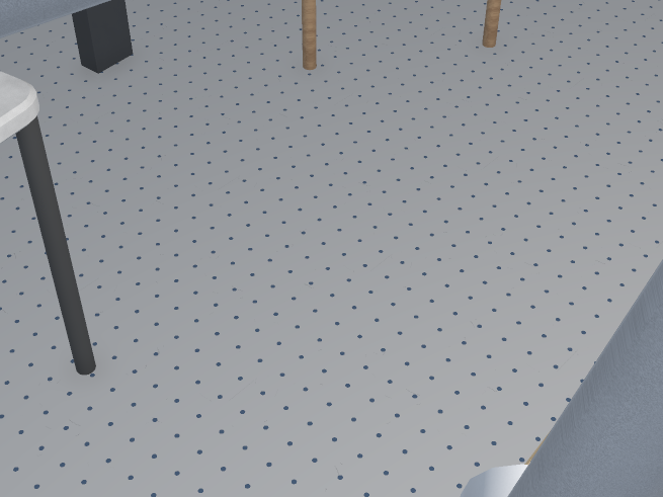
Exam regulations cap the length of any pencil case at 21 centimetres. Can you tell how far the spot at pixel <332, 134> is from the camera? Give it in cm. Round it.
181 centimetres.
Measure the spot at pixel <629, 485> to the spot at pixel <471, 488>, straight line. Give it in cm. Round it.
10 centimetres or so.
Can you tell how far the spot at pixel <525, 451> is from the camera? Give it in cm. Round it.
It's roughly 130 centimetres from the lens.
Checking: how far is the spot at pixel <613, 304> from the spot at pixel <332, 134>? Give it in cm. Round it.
I get 61 centimetres.
